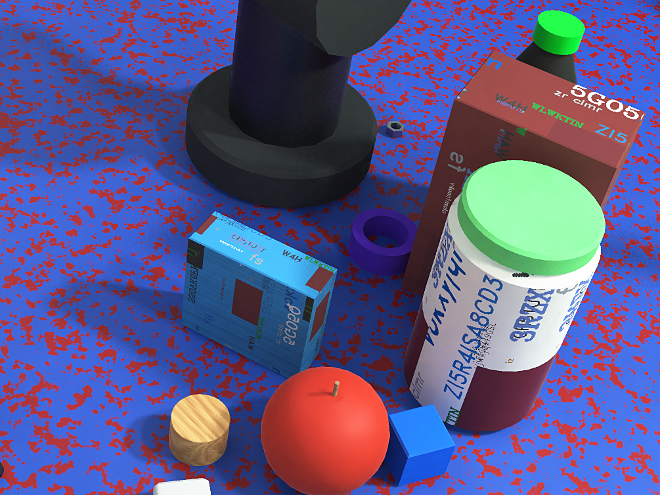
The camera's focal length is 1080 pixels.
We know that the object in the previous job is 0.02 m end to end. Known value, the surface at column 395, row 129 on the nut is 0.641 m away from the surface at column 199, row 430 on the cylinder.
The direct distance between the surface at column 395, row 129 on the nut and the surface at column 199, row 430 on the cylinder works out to 0.641 m.
